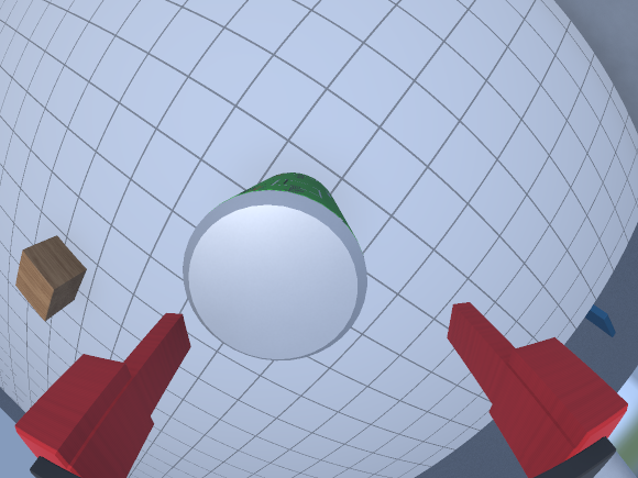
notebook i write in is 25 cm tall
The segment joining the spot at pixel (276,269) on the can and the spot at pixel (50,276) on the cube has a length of 23.4 cm.
